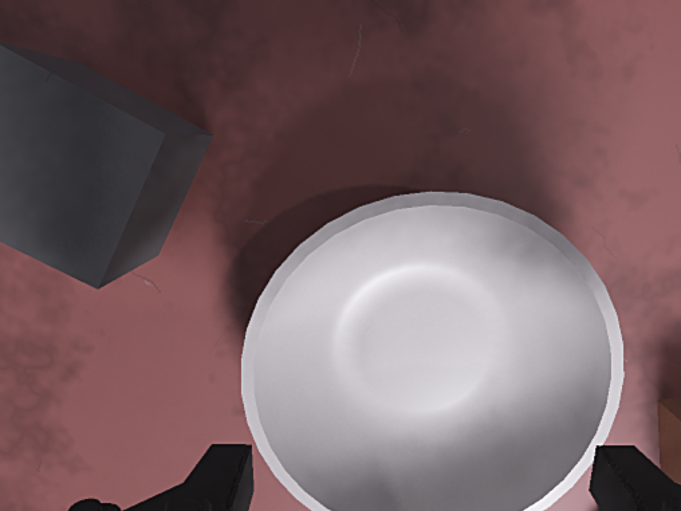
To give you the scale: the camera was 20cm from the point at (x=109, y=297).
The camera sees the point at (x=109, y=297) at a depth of 20cm.
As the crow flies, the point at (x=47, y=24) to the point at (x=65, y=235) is 7.6cm.
